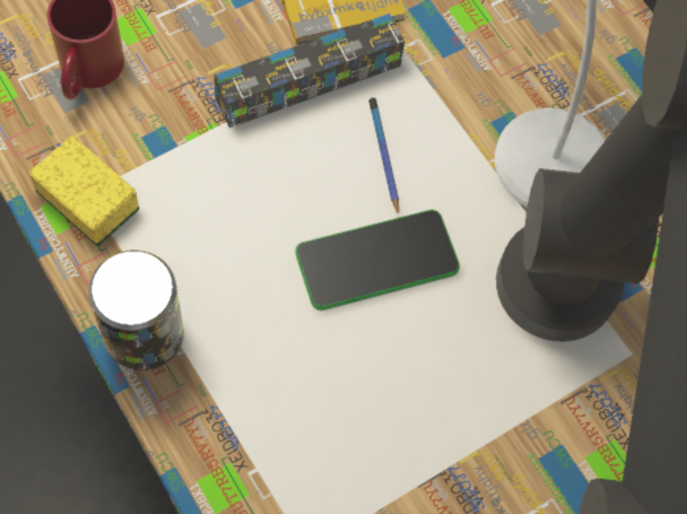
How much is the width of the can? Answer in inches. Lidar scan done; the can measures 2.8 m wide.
It looks closer to 2.8in, so I'd double-check that 2.8 m.

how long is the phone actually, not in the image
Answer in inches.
around 5.8in

